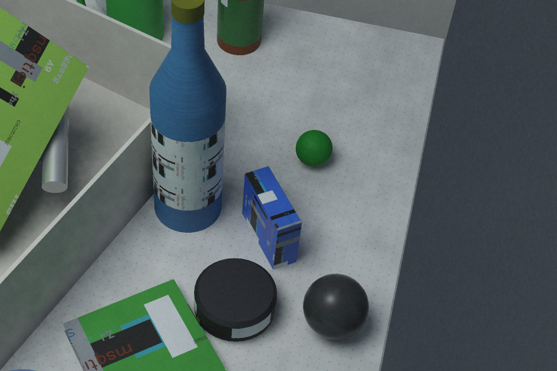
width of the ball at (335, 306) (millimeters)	65
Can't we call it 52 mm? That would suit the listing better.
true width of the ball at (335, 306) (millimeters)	65
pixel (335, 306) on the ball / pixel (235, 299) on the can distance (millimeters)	104
